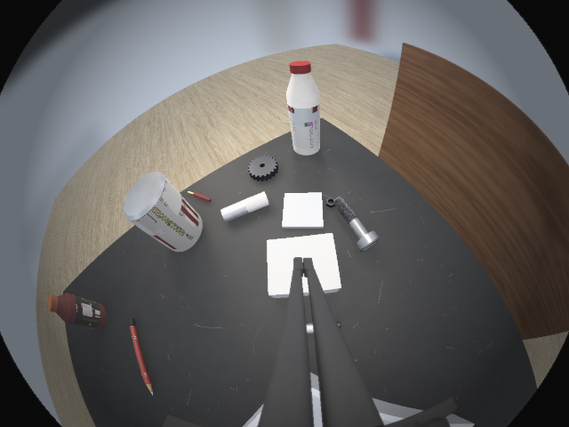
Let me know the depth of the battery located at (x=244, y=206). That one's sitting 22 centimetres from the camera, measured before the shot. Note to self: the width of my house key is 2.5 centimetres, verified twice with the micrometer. 22 centimetres
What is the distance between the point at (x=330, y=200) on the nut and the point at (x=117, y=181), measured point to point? About 222 centimetres
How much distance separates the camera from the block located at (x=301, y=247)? About 17.2 centimetres
